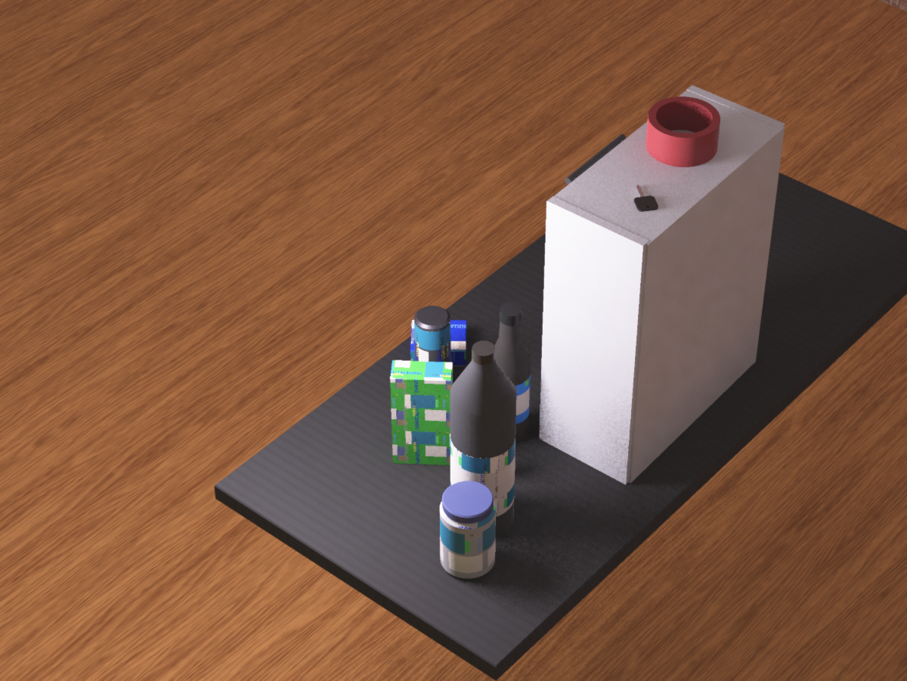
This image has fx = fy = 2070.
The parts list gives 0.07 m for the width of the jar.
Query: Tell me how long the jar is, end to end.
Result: 0.13 m
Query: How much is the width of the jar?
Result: 0.07 m
